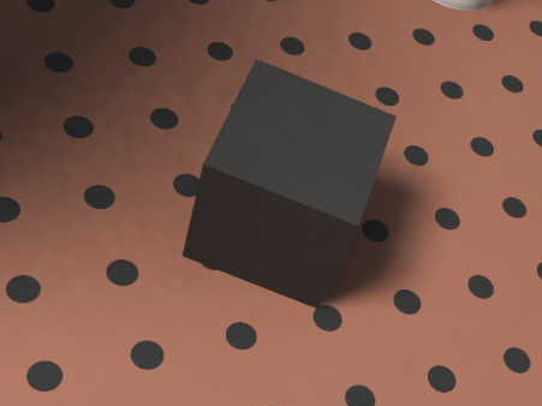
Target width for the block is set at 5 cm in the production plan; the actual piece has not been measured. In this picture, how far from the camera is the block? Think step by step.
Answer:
True span ≈ 5.0 cm
Edge pixels: (209, 153), (362, 214)
Span in the image = √((362 − 209)² + (214 − 153)²) = 165 px
Focal length ≈ 940 px
Distance = focal length × true span / span in the image = 940 × 5.0 / 165 = 28.5 cm
